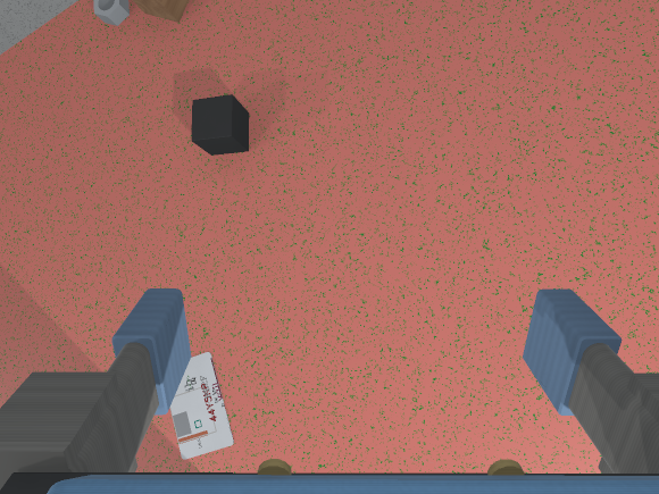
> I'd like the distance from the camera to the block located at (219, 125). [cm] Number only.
40.6
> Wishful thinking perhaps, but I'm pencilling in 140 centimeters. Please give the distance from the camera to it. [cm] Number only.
40.6
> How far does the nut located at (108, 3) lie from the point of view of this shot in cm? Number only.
50
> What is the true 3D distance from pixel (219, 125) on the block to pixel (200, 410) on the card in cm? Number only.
26.2
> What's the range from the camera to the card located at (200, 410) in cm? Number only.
41.2
